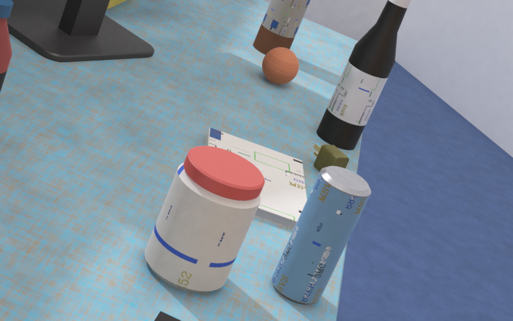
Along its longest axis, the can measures 14 centimeters.
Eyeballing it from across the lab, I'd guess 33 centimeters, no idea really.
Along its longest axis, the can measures 14 centimeters.
